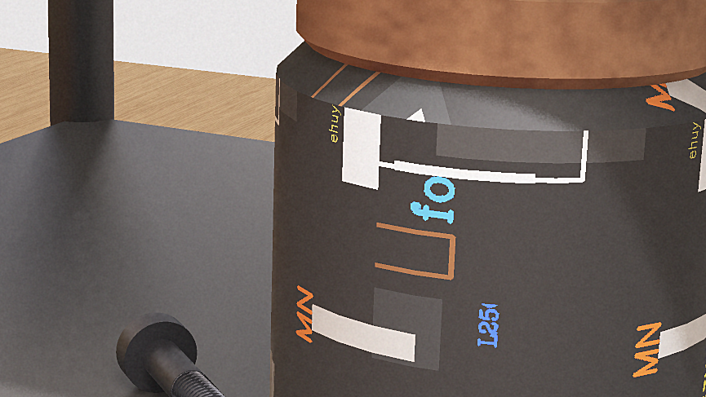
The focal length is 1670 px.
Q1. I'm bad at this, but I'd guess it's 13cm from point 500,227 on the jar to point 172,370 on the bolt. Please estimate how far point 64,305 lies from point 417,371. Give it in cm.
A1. 15.7 centimetres.

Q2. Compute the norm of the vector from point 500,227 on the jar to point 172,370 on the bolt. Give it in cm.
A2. 10.2 centimetres.

